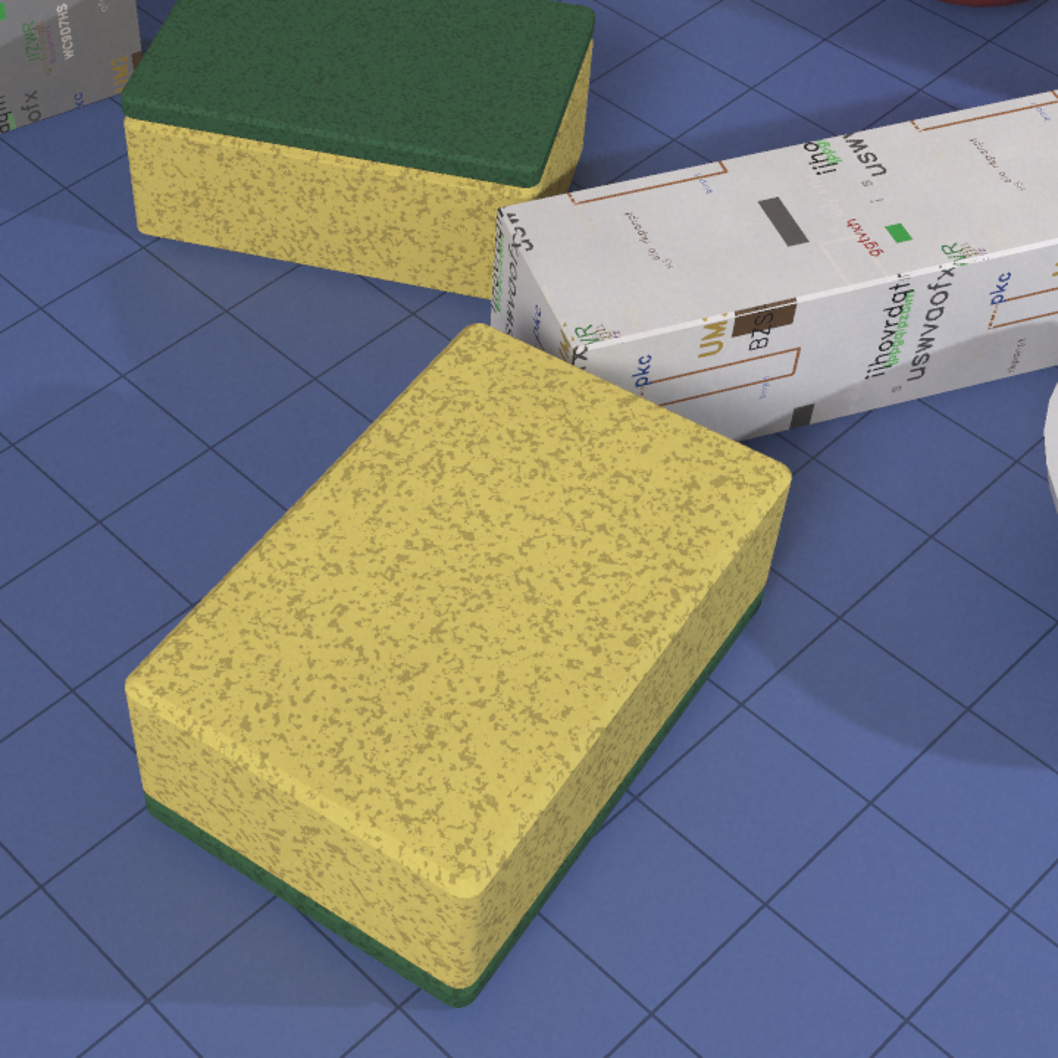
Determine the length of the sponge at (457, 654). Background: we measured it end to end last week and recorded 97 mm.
97 mm.

